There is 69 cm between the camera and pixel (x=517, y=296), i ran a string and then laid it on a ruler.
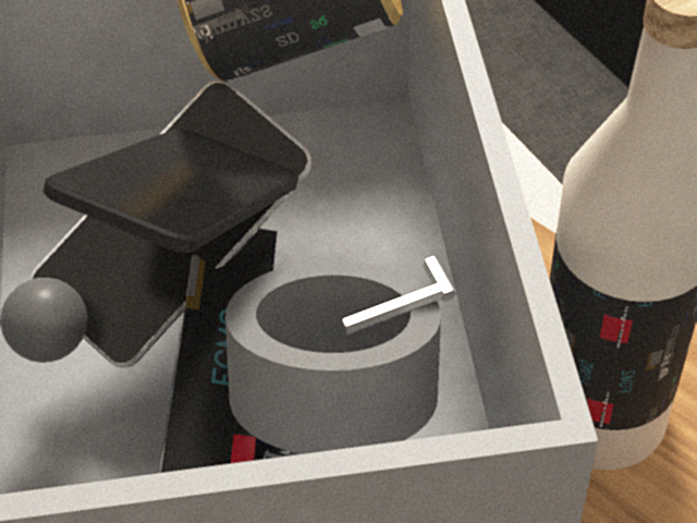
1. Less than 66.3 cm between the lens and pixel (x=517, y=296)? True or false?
false
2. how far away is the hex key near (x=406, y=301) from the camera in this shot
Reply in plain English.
That's 72.7 cm.
